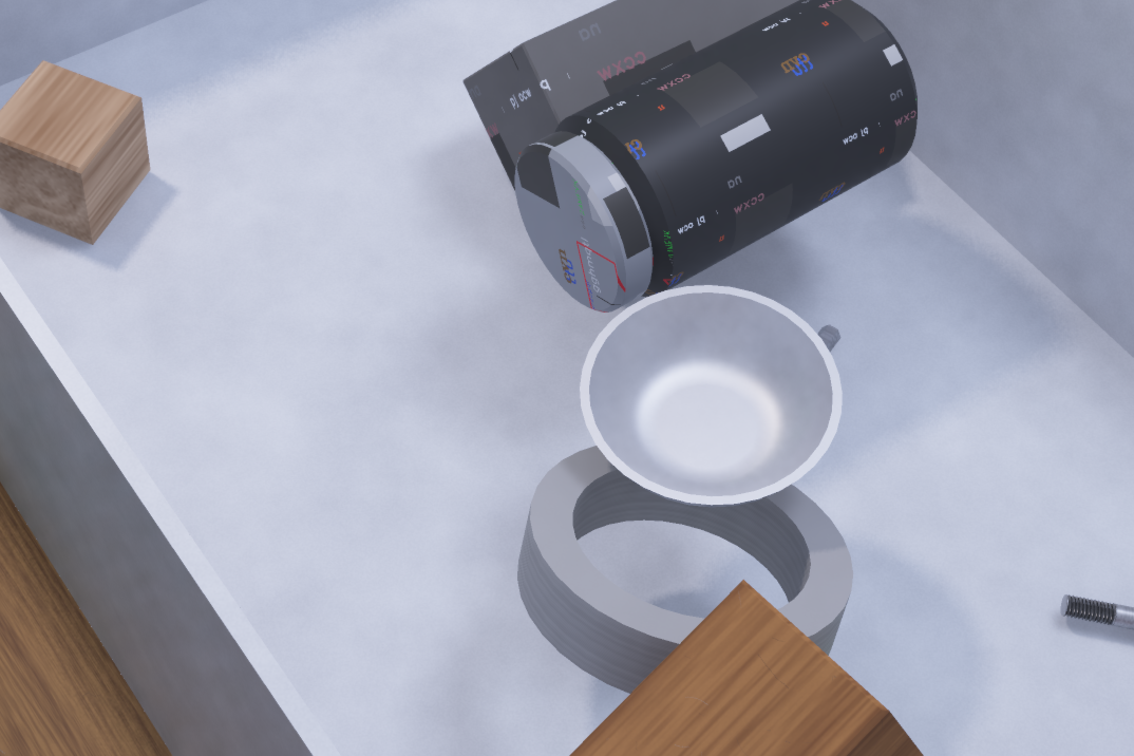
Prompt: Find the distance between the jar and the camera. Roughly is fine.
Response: 64 cm

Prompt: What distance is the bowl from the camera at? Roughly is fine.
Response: 63 cm

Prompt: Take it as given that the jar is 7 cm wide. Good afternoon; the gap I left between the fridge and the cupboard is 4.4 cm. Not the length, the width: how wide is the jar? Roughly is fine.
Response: 7 cm

